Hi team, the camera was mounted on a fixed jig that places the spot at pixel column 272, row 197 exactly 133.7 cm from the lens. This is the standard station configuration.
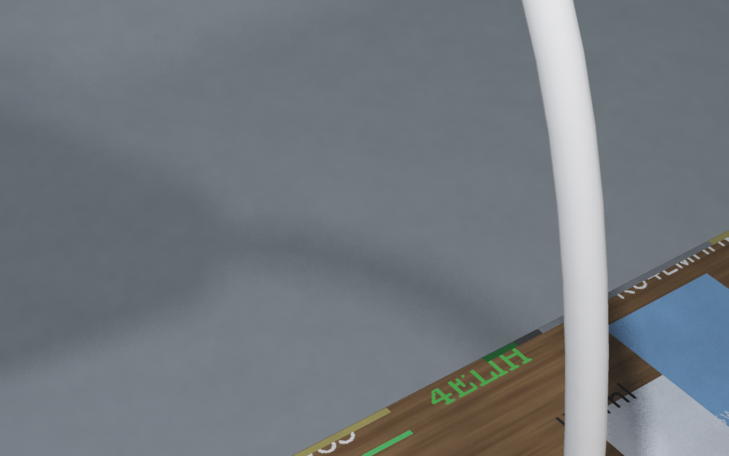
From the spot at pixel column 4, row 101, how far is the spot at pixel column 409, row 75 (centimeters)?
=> 40.6
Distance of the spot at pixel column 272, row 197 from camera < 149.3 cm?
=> yes
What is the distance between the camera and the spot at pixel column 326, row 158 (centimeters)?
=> 138.6
